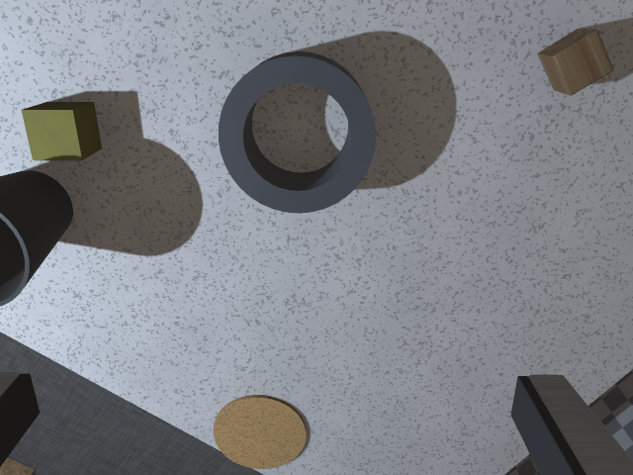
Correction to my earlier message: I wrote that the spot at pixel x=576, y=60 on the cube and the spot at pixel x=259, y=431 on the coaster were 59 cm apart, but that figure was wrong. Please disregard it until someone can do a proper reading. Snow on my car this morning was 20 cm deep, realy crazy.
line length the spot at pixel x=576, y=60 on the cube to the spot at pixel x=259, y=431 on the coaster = 43 cm.
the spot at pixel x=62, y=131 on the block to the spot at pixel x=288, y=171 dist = 17 cm.
